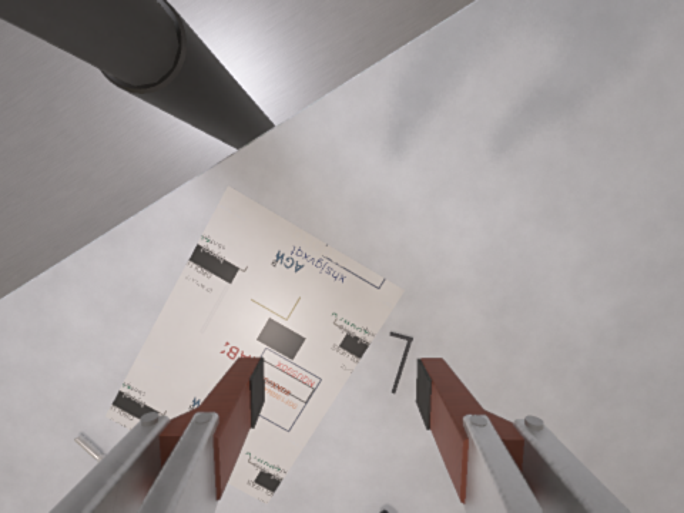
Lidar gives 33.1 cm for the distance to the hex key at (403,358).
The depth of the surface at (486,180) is 31 cm.
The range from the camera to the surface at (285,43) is 85.3 cm.
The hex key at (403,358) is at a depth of 33.1 cm.
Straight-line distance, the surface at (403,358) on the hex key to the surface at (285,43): 83.8 cm.
